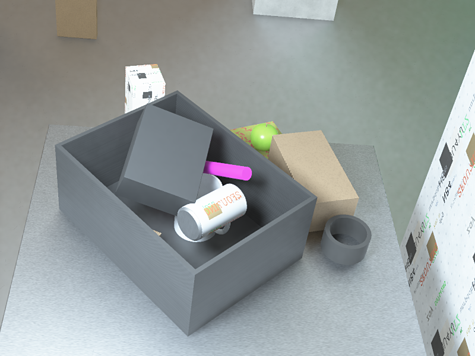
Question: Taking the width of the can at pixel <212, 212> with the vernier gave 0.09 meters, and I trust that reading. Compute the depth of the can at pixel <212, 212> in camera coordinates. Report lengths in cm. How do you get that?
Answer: Actual size ≈ 9.0 cm, as given
Edges: (203, 195), (220, 227)
Size in the image = √((220 - 203)² + (227 - 195)²) = 36 px
Focal length ≈ 760 px
Depth = focal length × actual size / size in the image = 760 × 9.0 / 36 = 190.0 cm
